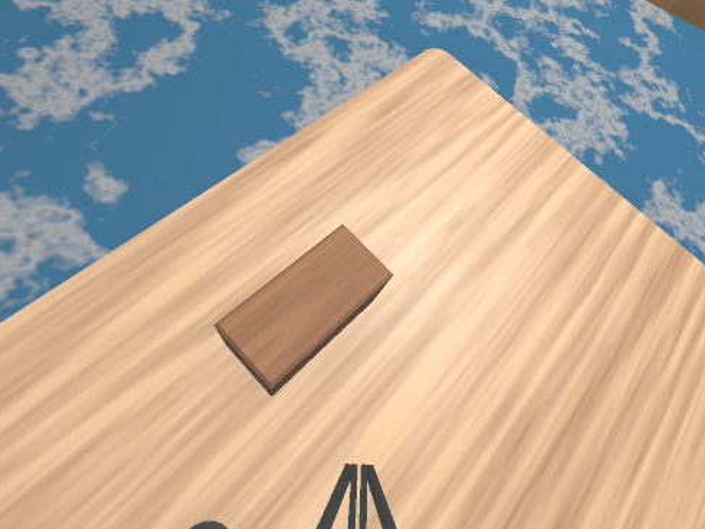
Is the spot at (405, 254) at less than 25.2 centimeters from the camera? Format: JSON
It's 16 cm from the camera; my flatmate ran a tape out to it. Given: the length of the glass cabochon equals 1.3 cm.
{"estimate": true}
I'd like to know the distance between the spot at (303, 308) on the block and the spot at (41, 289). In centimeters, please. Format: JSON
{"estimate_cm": 9.4}
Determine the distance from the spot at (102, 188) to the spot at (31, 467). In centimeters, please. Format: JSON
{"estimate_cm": 9.6}
